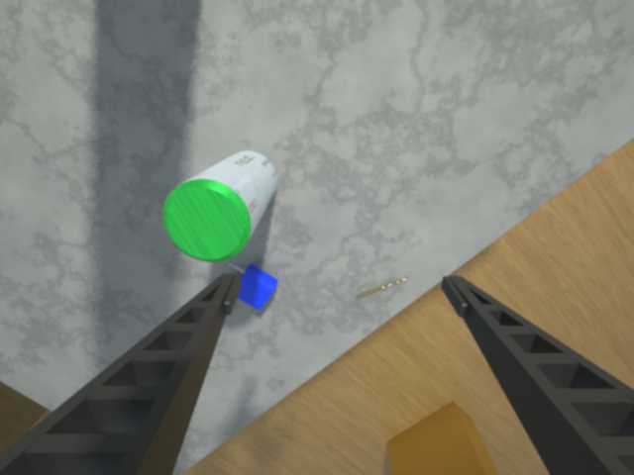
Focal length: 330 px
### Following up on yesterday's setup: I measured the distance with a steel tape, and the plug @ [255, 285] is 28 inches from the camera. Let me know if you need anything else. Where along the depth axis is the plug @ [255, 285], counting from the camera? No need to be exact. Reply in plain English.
The answer is 28 inches.

